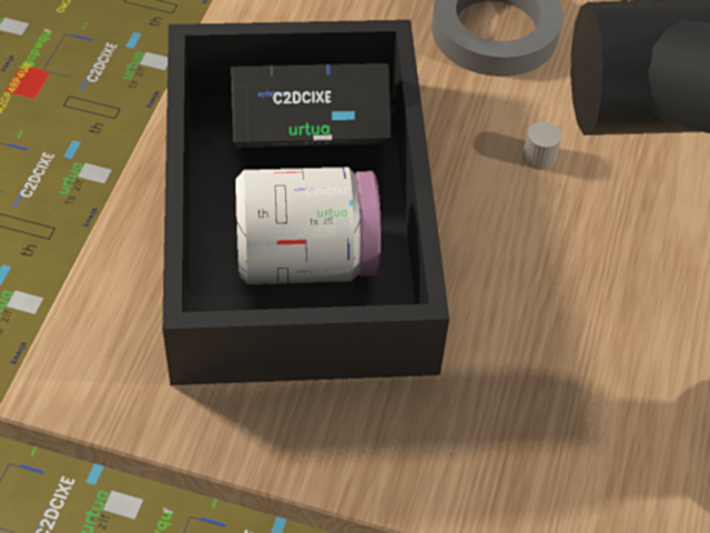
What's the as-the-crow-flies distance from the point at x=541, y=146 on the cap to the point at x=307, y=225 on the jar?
Around 234 mm.

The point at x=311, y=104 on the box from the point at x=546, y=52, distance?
Around 254 mm.

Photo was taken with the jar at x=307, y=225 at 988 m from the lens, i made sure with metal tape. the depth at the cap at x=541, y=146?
Around 1111 mm.

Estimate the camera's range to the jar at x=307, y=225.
Roughly 988 mm. The 988 m figure must have the wrong number or unit.

